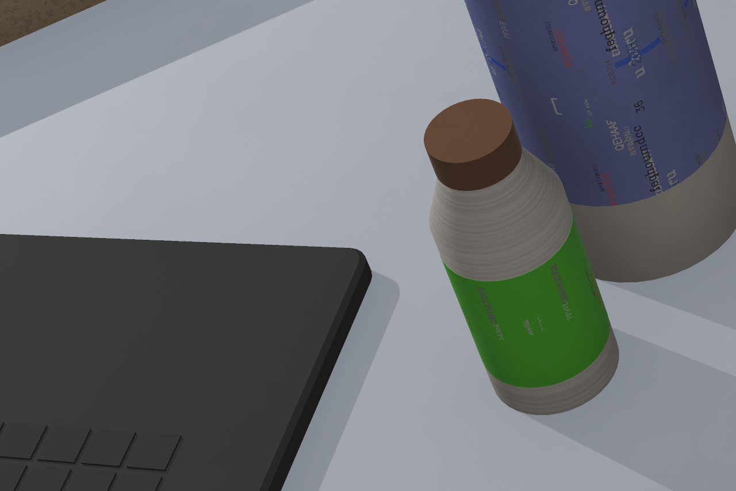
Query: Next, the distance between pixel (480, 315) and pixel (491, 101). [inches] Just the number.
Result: 3
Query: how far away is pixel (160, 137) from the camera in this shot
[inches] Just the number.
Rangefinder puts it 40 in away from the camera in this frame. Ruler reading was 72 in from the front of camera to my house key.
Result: 40
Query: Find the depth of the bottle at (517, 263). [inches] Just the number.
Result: 31.8
